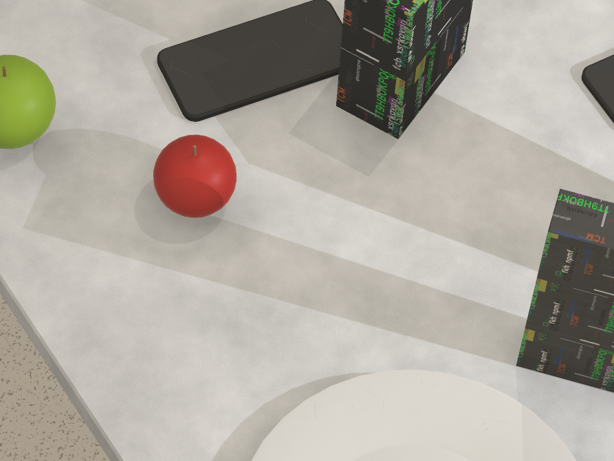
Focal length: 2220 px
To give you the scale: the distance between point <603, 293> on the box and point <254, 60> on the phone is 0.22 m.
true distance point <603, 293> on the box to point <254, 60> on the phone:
0.22 m
